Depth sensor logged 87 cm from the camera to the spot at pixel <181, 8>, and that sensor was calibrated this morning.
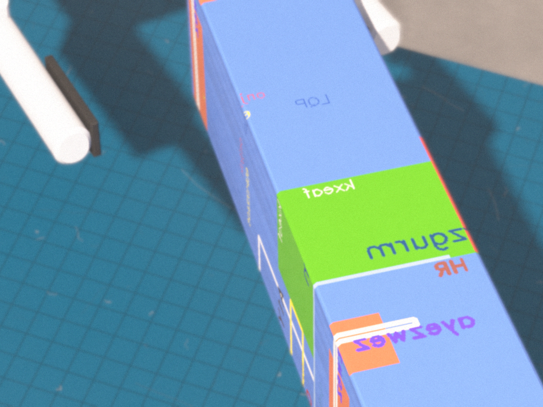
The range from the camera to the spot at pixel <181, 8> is 87 cm.
